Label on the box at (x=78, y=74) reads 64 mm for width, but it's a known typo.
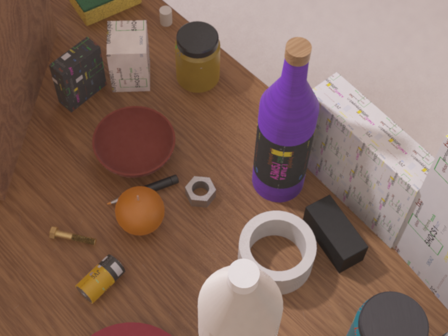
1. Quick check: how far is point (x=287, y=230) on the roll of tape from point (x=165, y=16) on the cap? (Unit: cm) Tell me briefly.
Somewhere around 42.7 centimeters.
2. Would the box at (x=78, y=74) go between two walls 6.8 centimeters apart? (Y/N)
N
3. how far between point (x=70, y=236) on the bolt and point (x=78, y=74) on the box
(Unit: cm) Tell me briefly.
24.4 centimeters
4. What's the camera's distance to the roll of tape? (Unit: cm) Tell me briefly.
Roughly 108.8 centimeters.
